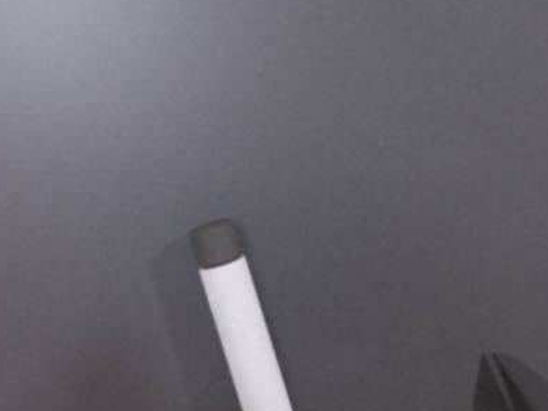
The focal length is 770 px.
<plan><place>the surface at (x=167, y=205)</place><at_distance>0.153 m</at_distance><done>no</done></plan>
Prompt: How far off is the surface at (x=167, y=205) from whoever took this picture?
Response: The surface at (x=167, y=205) is at a depth of 0.178 m.

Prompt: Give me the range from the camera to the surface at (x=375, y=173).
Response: Seen from the camera, the surface at (x=375, y=173) lies at a depth of 0.181 m.

